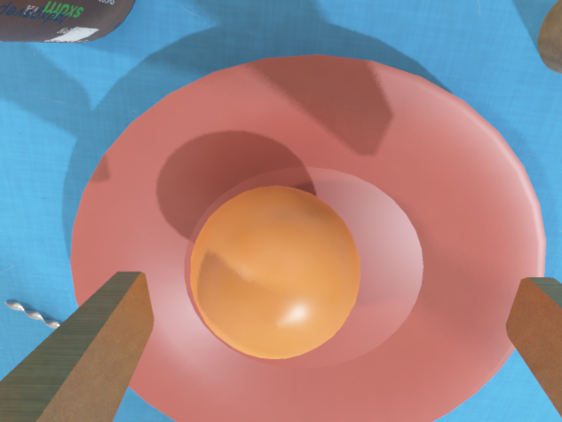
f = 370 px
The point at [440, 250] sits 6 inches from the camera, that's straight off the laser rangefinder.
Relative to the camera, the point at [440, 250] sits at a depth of 6 inches.
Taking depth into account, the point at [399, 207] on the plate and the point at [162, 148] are 4 inches apart.
